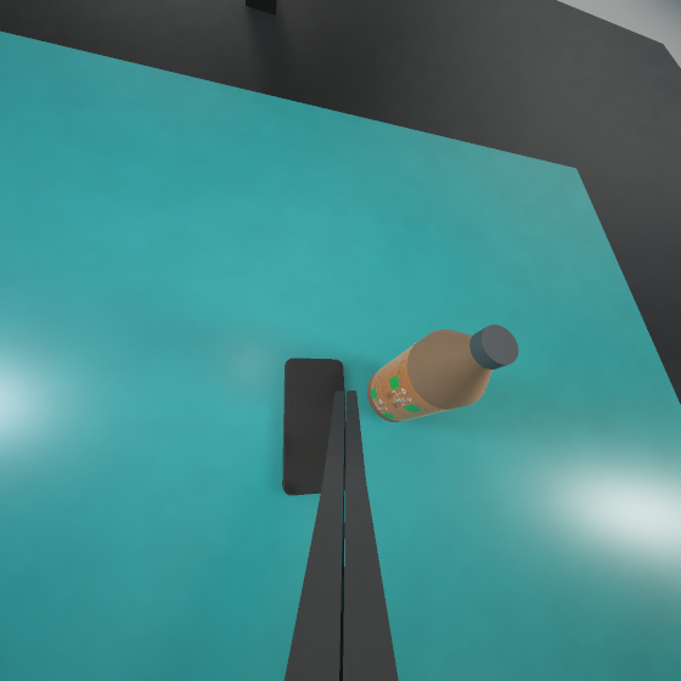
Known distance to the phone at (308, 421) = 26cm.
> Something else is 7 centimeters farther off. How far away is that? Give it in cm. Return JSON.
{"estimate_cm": 33}
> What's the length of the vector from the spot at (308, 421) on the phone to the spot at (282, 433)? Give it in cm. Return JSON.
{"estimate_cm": 2.4}
